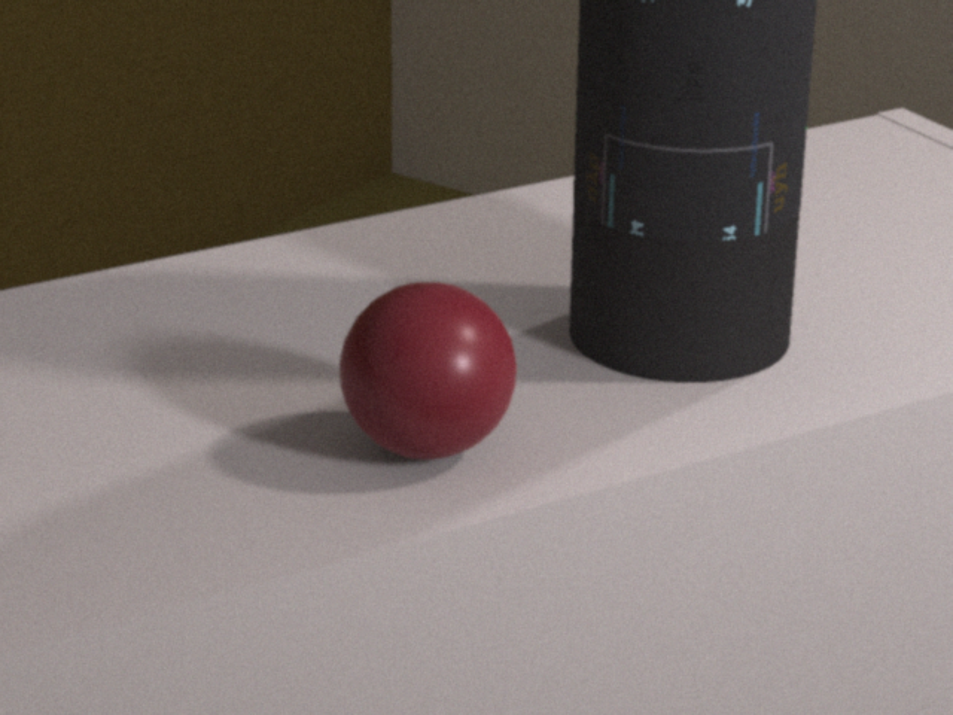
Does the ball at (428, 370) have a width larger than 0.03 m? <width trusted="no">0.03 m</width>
Yes.
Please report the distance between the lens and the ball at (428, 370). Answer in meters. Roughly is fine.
~0.53 m.
